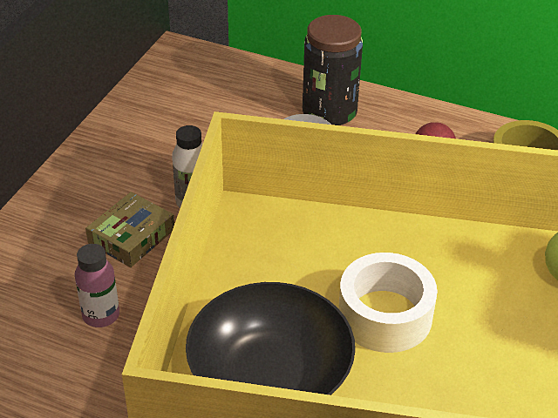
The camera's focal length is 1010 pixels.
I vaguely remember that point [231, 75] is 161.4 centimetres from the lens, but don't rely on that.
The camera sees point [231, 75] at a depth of 147.4 centimetres.
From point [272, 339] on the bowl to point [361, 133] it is 26.6 centimetres.
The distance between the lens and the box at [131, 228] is 119.9 centimetres.
